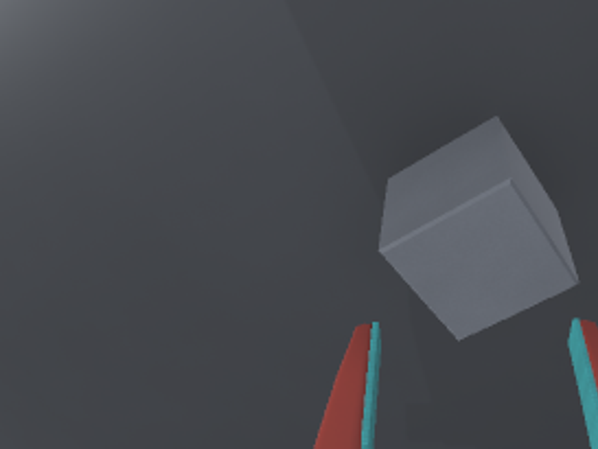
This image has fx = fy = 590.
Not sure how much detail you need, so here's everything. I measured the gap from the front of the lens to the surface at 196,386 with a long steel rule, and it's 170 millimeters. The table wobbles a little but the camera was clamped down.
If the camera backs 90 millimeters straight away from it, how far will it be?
Going by the figure you gave, it's 260 millimeters.
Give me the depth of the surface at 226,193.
Depth: 129 millimeters.
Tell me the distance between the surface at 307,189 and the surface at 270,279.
Straight line: 27 millimeters.
